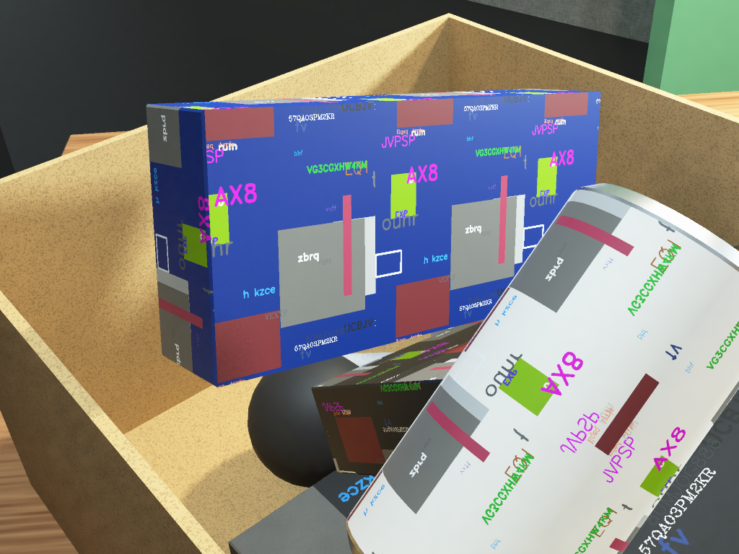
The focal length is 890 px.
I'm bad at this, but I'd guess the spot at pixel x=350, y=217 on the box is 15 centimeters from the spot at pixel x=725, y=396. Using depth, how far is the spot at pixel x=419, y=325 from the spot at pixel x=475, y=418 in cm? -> 10.2 cm
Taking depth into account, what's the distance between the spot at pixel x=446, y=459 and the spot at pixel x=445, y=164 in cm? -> Around 12.7 cm.
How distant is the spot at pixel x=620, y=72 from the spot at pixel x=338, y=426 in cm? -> They're about 269.4 cm apart.
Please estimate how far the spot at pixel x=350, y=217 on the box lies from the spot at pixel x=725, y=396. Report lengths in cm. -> 13 cm or so.
